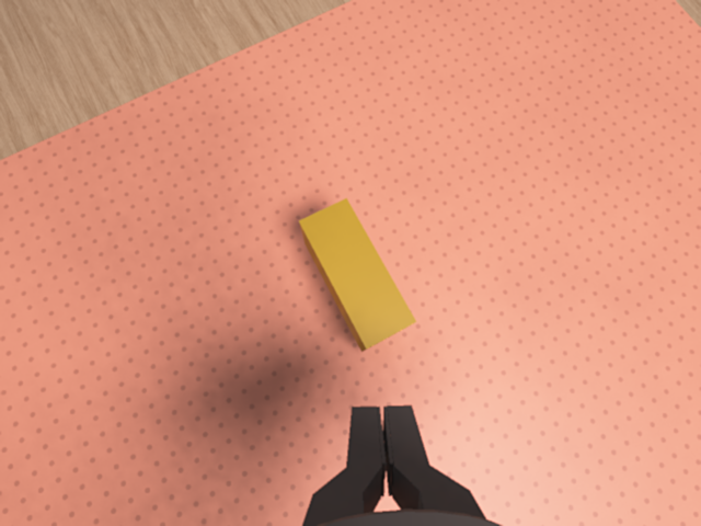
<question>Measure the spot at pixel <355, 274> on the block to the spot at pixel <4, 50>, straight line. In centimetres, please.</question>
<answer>about 128.6 cm</answer>
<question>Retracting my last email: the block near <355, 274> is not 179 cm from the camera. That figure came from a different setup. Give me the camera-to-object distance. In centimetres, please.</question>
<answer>about 20.6 cm</answer>
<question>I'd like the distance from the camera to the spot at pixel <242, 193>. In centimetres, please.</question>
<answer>about 25.9 cm</answer>
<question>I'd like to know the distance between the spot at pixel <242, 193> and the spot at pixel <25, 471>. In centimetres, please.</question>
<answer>about 18.9 cm</answer>
